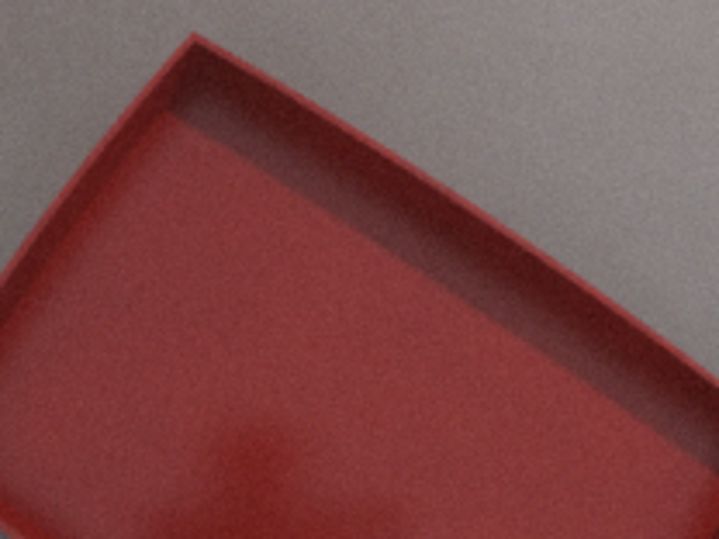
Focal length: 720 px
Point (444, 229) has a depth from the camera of 259 mm.
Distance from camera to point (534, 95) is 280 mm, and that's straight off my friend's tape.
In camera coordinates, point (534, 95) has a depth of 280 mm.
